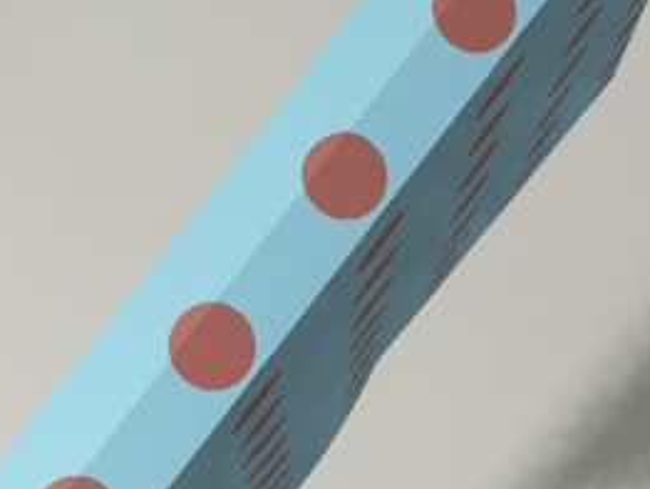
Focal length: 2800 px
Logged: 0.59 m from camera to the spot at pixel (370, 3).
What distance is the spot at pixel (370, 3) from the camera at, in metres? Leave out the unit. 0.59
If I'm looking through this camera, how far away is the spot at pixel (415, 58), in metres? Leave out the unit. 0.58
